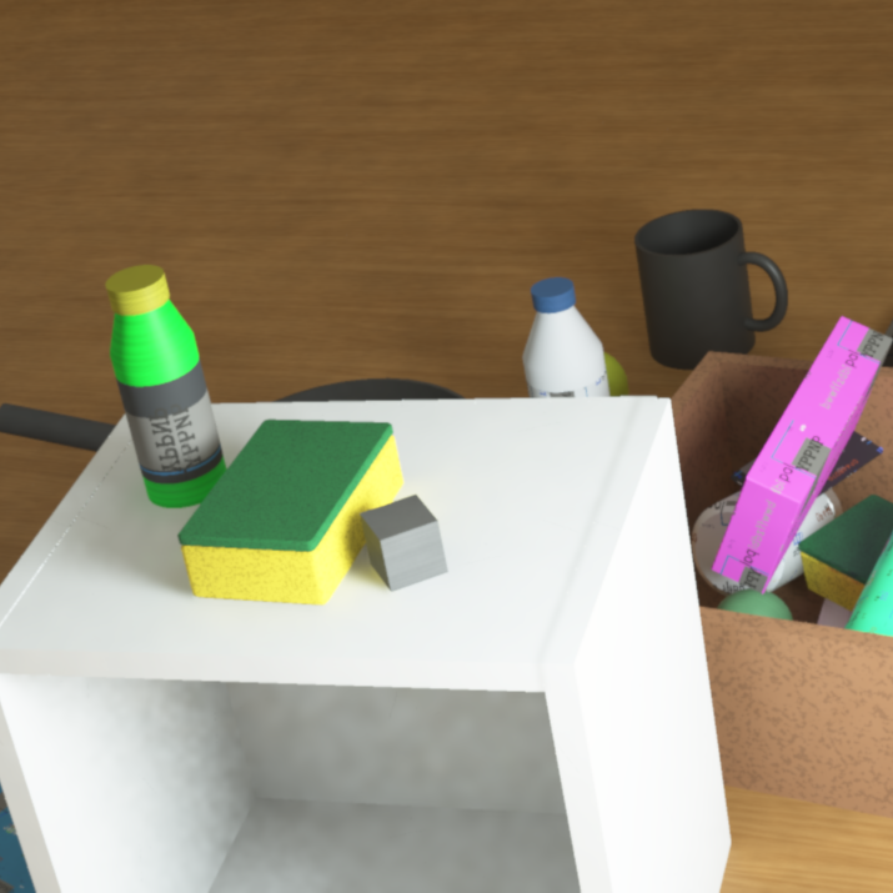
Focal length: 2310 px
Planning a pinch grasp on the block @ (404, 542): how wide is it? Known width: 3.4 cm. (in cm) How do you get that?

Physical size ≈ 3.4 cm (as stated)
So the width is 3.4 cm.
